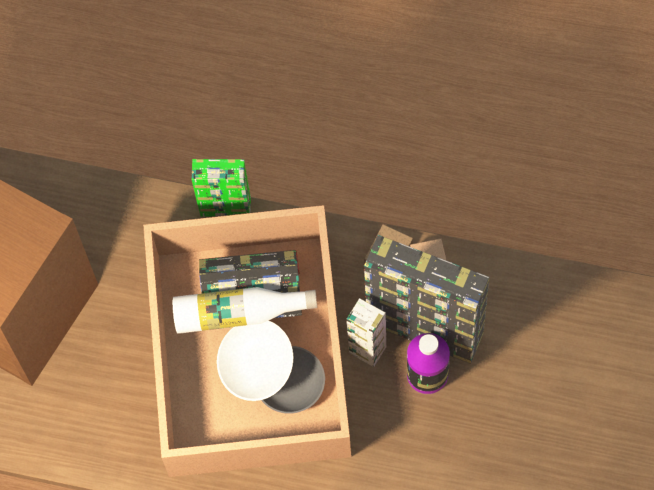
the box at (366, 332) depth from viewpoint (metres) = 3.45
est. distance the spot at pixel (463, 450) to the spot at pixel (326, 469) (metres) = 0.23
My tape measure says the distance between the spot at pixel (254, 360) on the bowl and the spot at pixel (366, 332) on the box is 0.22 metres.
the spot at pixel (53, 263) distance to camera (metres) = 3.33
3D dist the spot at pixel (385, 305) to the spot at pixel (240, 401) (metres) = 0.29
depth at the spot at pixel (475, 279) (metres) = 3.28
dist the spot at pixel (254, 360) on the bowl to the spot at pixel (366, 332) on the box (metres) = 0.22
